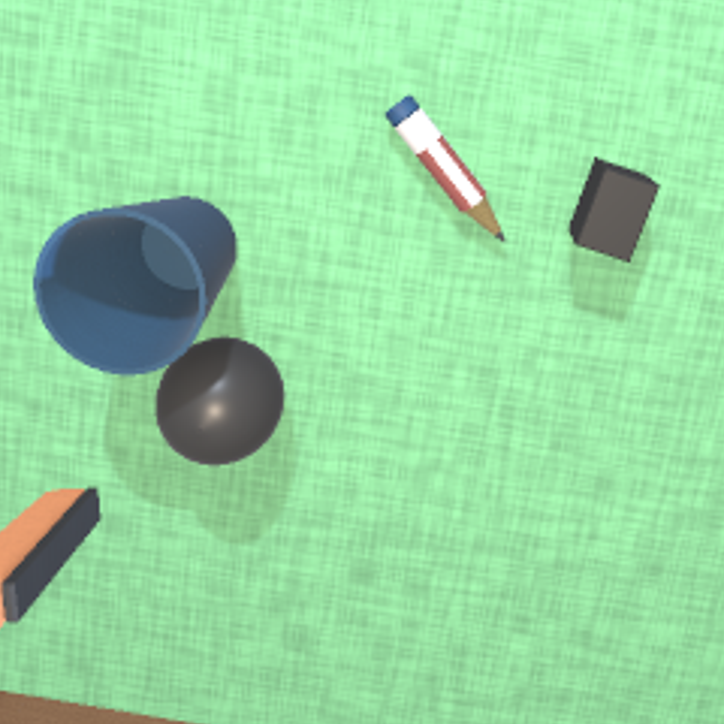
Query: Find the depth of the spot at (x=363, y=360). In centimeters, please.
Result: 45.6 cm.
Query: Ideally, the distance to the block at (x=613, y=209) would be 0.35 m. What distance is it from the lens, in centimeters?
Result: 36.5 cm.
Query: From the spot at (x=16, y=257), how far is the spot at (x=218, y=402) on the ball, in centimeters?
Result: 15.8 cm.
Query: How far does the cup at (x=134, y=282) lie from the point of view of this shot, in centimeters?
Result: 43.4 cm.
